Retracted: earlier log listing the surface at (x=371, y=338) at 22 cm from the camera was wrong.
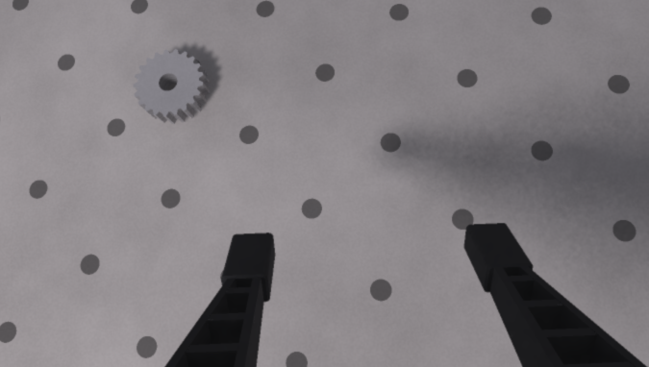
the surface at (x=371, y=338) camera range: 16 cm
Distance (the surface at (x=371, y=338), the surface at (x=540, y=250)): 6 cm
